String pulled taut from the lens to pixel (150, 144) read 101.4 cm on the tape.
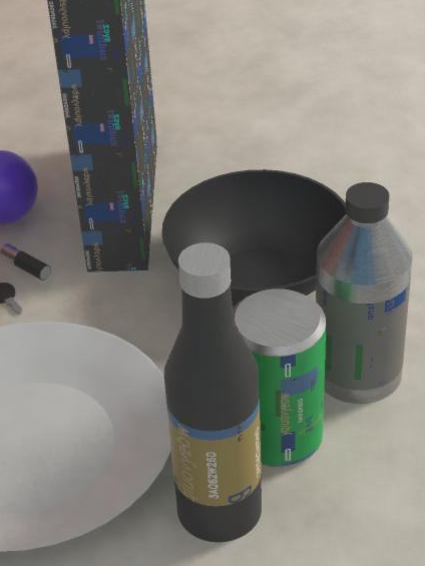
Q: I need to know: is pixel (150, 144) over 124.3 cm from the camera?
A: No.
